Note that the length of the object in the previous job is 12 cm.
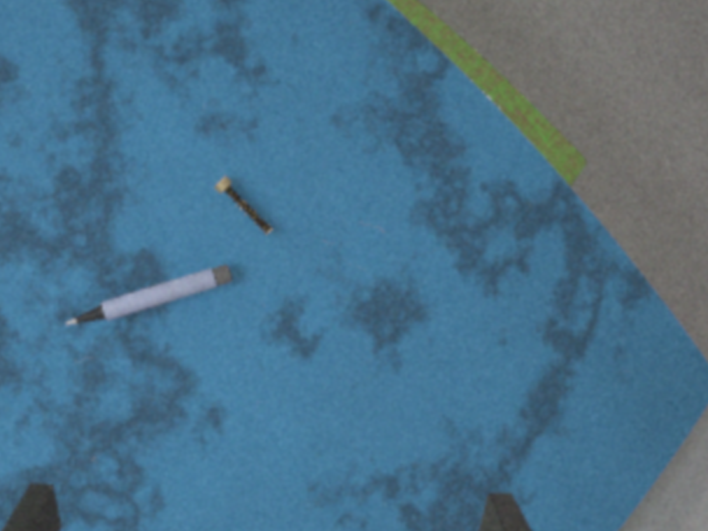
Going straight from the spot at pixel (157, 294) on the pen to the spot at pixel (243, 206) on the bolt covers 7 cm.
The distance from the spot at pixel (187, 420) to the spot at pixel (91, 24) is 23 cm.
